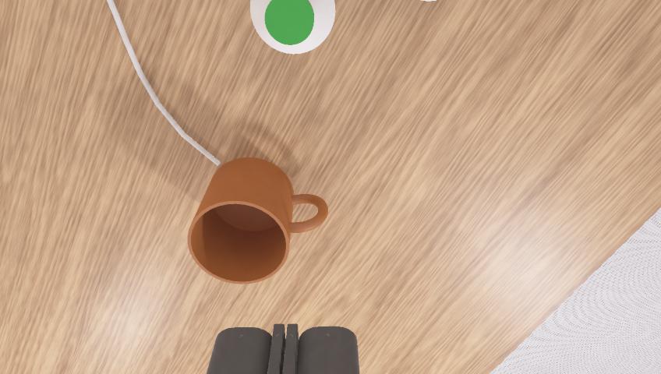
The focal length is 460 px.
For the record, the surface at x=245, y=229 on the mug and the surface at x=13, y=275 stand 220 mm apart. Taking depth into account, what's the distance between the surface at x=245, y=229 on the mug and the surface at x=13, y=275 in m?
0.22
